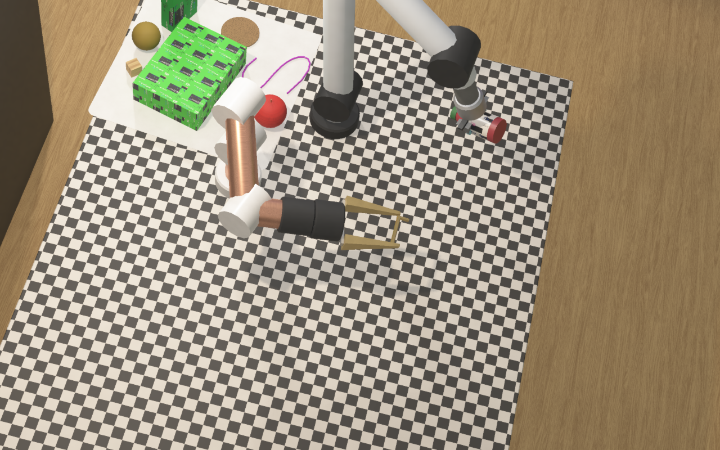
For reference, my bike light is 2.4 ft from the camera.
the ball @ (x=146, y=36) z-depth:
10.4 ft
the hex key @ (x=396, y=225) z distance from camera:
9.4 ft
